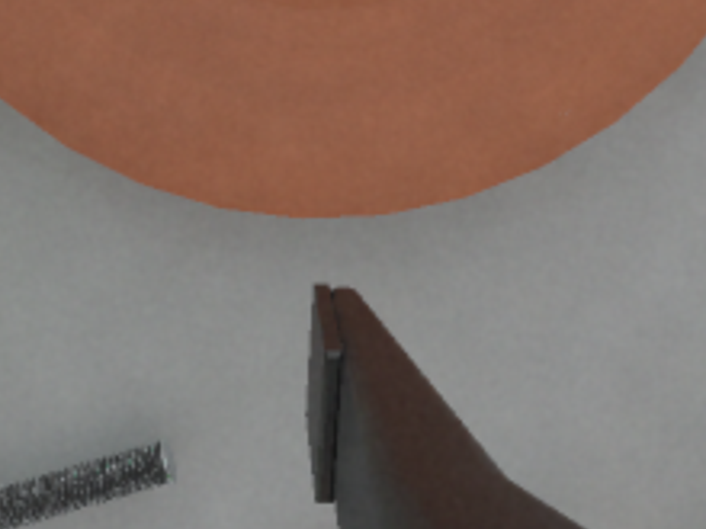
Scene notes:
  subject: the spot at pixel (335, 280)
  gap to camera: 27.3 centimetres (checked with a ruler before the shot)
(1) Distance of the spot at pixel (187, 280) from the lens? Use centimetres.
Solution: 27.1
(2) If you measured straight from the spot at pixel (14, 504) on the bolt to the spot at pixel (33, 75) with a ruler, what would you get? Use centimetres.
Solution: 8.4
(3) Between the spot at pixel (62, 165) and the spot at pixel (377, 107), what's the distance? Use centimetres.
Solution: 6.1
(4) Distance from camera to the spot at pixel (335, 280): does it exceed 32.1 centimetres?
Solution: No.
